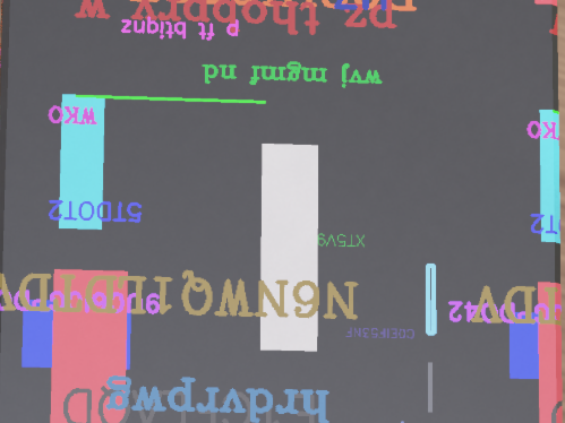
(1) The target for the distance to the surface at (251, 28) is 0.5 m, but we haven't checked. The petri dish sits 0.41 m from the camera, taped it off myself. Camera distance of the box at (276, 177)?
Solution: Measured from the camera, the box at (276, 177) is 0.361 m away.
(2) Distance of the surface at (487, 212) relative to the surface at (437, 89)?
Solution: The Euclidean distance from the surface at (437, 89) to the surface at (487, 212) measures 0.015 m.
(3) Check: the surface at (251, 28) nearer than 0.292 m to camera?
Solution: no
